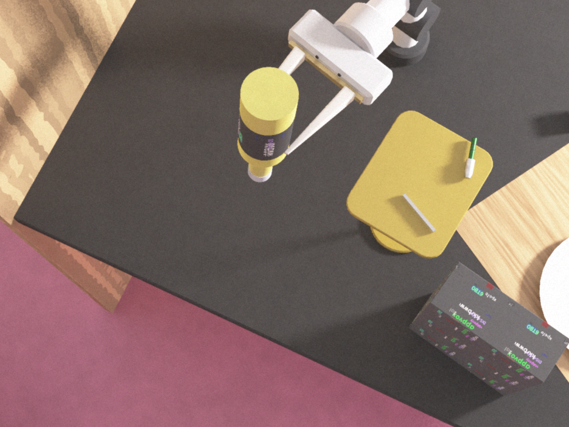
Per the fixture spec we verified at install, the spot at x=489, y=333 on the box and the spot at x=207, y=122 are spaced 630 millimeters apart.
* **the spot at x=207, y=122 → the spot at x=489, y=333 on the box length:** 630 millimeters
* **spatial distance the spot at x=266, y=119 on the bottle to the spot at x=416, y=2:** 344 millimeters
